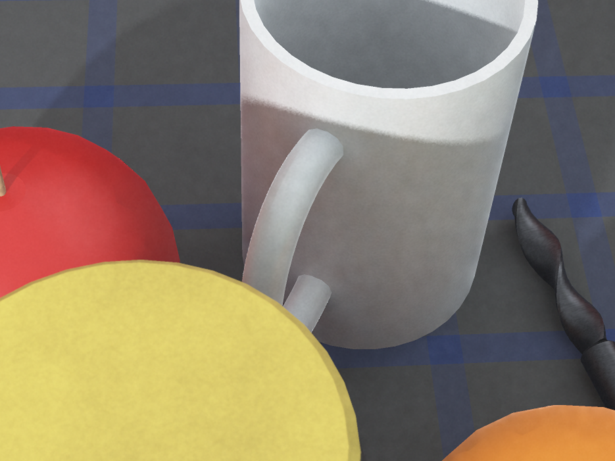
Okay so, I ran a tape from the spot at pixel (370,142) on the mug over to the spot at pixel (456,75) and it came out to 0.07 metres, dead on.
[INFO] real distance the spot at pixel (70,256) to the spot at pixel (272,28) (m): 0.08
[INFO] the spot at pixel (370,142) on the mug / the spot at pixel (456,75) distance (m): 0.07
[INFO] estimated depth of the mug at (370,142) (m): 0.28
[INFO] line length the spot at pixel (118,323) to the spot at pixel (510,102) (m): 0.12
